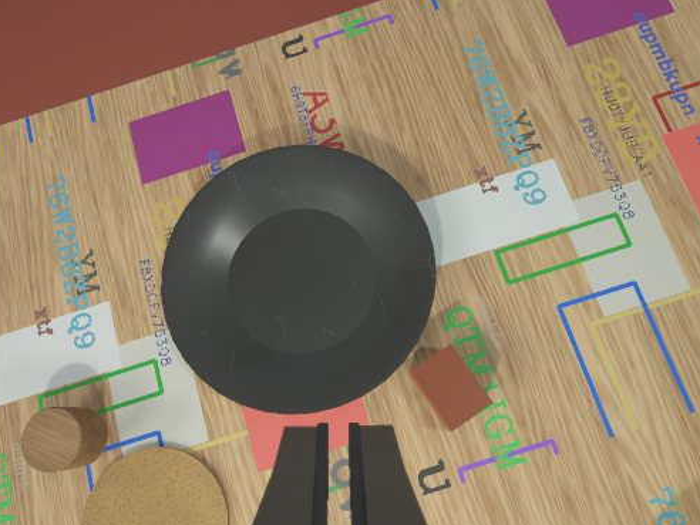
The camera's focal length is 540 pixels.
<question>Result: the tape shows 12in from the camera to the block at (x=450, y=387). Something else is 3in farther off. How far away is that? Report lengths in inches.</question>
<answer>15in</answer>
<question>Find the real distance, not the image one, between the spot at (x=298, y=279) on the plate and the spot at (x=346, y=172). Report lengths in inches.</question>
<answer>approximately 3.1in</answer>
